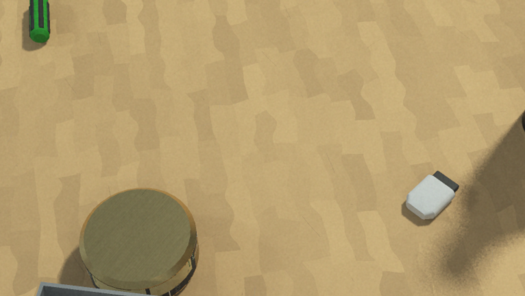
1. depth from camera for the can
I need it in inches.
approximately 21.4 in
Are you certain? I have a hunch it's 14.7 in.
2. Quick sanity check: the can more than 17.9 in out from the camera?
yes
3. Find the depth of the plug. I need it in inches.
approximately 23.1 in
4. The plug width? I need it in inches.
approximately 1 in
